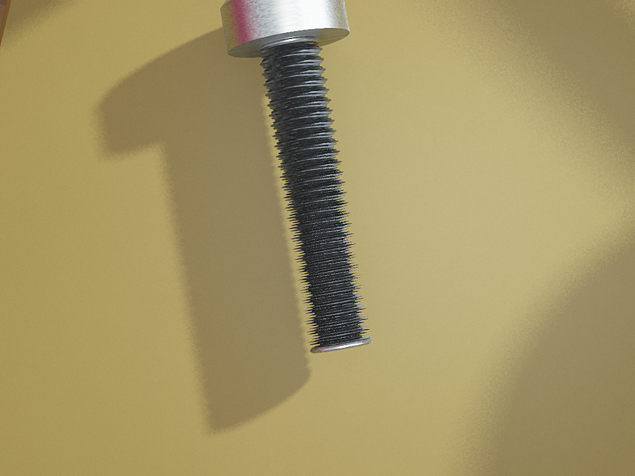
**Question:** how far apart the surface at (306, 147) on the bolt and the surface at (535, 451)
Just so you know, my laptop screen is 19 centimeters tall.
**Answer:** 12.1 centimeters

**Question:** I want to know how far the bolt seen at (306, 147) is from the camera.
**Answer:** 42.8 centimeters

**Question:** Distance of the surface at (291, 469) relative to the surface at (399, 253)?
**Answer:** 7.7 centimeters

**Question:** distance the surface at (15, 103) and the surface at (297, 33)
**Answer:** 9.8 centimeters

